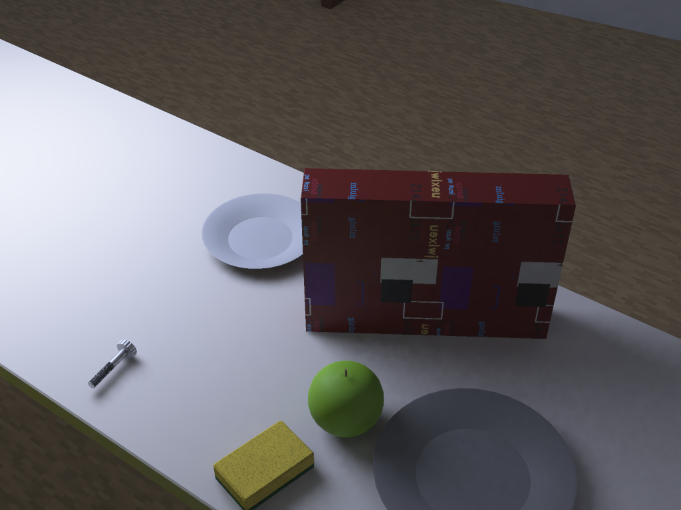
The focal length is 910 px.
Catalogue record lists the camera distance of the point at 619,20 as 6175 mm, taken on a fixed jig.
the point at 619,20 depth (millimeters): 6175
